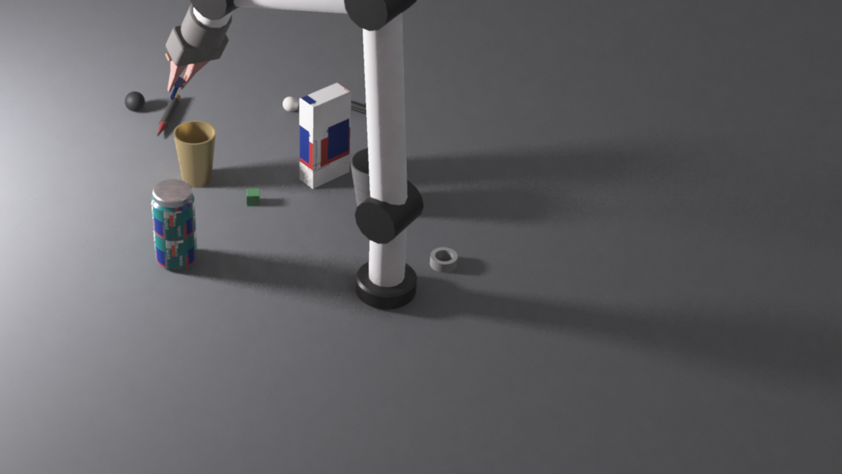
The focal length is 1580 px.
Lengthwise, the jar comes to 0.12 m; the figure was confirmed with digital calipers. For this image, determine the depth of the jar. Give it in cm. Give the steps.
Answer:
Actual span = 12.0 cm, as given
Edges: (171, 179), (177, 269)
Apparent span = √((177 − 171)² + (269 − 179)²) = 90 px
Depth = focal length × actual span ÷ apparent span = 1580 × 12.0 ÷ 90 = 210.7 cm
